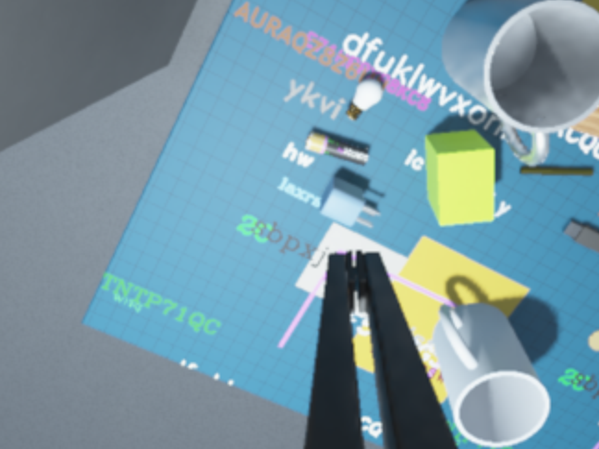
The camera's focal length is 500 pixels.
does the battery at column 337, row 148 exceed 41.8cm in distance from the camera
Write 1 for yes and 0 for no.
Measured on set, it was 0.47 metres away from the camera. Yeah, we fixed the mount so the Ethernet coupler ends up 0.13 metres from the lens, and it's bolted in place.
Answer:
1
